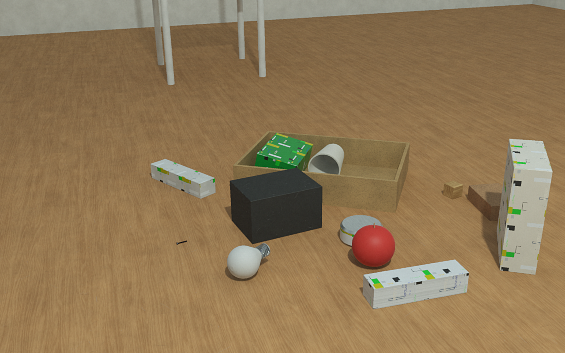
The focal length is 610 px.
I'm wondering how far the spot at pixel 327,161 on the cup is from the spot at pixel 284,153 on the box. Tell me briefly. Close to 146 mm.
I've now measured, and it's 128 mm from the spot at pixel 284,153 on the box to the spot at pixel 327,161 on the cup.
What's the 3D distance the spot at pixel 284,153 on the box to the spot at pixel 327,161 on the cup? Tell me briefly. I'll go with the given 128 mm.
